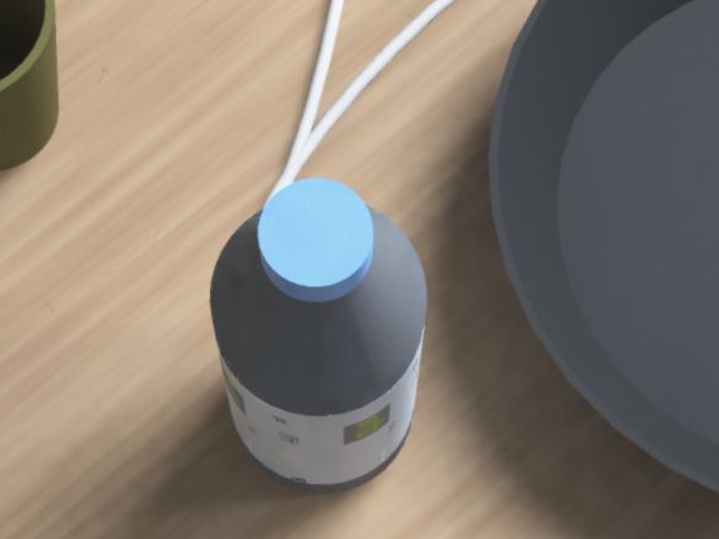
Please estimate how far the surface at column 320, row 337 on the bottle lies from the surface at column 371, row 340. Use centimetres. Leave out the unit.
1.6
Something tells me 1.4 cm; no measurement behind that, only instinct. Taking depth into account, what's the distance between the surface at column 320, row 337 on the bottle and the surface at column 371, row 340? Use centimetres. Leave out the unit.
1.6
